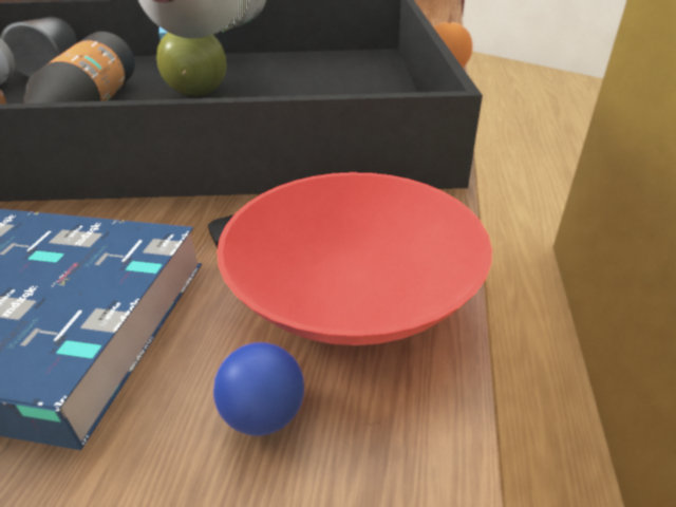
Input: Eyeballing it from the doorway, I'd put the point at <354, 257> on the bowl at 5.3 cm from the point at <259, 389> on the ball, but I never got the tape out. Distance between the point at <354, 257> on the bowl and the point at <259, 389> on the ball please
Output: Close to 13.7 cm.
